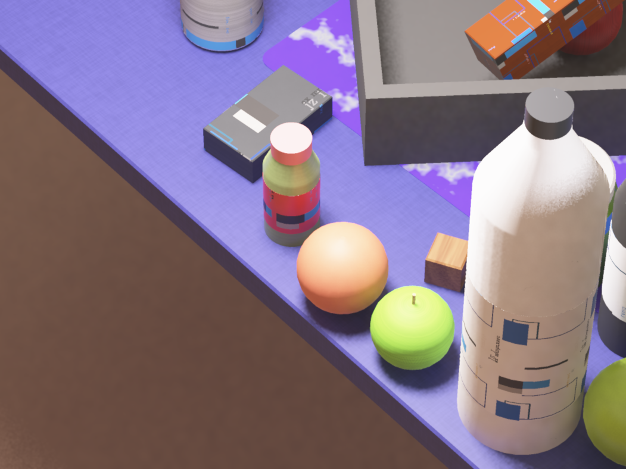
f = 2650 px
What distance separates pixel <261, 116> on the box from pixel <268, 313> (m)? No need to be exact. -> From pixel <261, 116> on the box to pixel <268, 313> it is 1 m.
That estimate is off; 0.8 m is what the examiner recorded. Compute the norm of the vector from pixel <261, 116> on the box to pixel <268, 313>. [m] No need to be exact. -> The Euclidean distance from pixel <261, 116> on the box to pixel <268, 313> measures 0.8 m.
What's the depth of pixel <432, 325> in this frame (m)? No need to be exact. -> Pixel <432, 325> sits 1.6 m from the camera.
